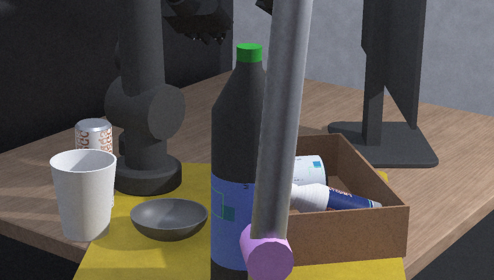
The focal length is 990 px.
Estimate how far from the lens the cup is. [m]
1.34 m.
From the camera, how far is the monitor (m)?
1.56 m.
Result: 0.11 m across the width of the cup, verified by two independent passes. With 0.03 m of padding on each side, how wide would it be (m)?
0.17 m.
